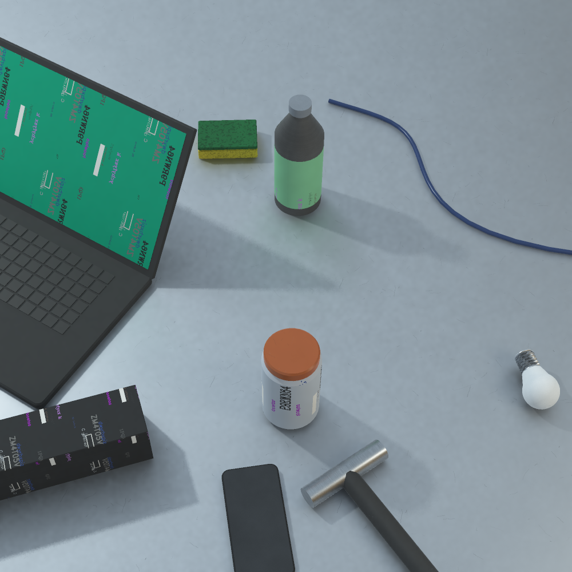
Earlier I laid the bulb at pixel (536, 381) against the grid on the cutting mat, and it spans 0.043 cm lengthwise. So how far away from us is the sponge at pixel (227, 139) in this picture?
roughly 152.3 cm

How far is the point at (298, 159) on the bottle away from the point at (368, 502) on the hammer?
roughly 46.5 cm

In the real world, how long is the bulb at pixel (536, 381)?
That 0.043 cm doesn't fit this picture. I'd estimate 7.9 cm.

